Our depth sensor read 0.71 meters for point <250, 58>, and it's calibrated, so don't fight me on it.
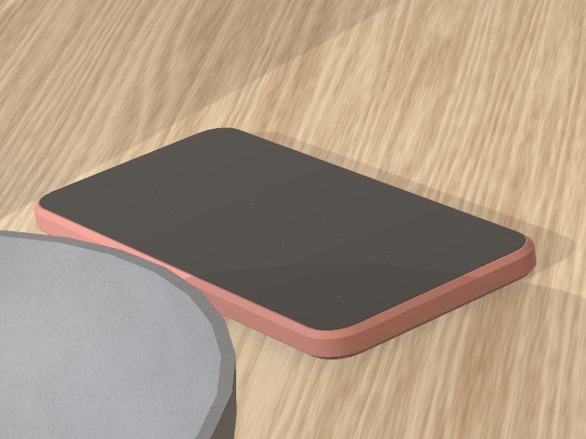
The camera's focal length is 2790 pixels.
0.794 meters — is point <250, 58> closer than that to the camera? Yes
